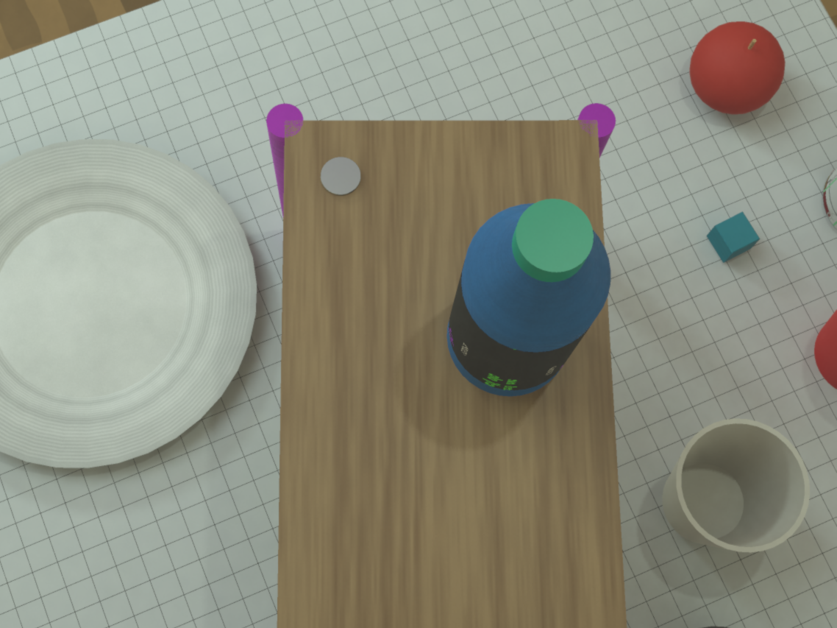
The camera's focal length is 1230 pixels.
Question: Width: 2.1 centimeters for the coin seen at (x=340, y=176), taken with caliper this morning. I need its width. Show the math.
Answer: Actual size = 2.1 cm (from the question)
There's nothing to calculate: the width is 2.1 cm.
